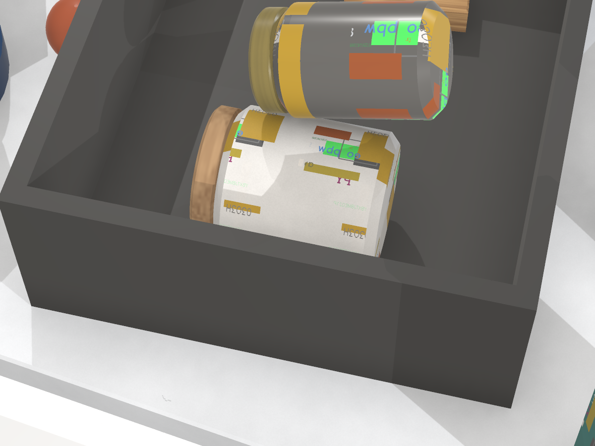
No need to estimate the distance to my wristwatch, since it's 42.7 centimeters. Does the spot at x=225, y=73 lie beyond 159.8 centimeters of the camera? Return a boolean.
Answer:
False
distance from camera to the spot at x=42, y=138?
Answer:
~85.1 centimeters
